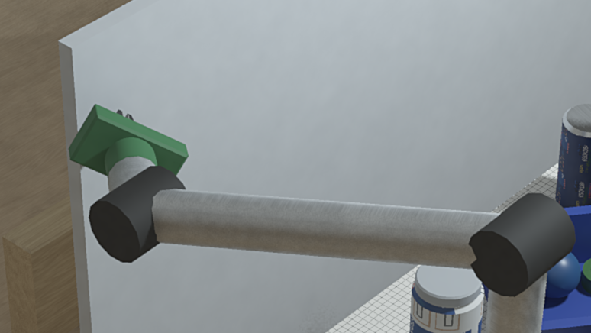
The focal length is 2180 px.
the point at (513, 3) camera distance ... 9.3ft.
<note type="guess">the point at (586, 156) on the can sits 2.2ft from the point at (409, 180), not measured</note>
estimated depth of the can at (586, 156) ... 8.2ft.
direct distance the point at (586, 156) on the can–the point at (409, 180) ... 1.2ft.
